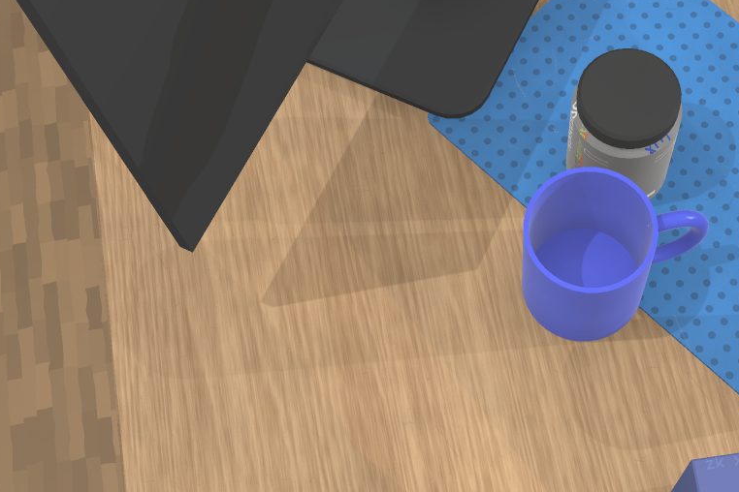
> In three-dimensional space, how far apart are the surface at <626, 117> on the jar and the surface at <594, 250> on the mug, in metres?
around 0.11 m
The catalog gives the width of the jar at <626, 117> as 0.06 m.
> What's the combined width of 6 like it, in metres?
0.36 m
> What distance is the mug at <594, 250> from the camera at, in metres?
around 0.76 m
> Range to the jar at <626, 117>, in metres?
around 0.69 m
